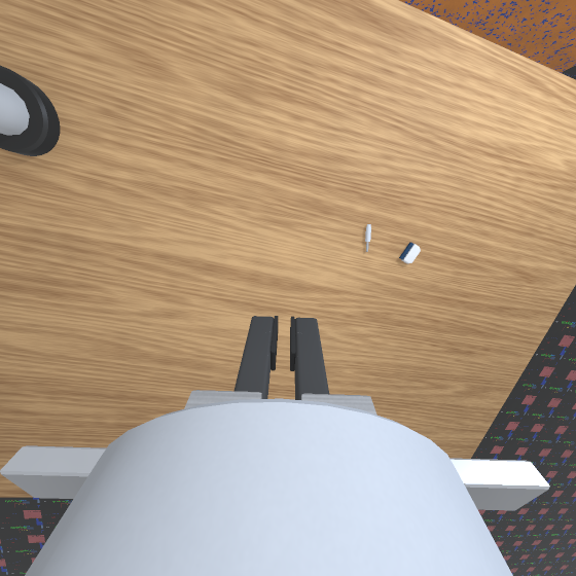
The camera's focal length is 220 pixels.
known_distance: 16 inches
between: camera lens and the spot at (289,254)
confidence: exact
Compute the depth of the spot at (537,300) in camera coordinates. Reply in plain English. The distance from the camera to the spot at (537,300) is 19.9 inches.
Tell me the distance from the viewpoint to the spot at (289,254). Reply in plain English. The camera depth at the spot at (289,254) is 16 inches.
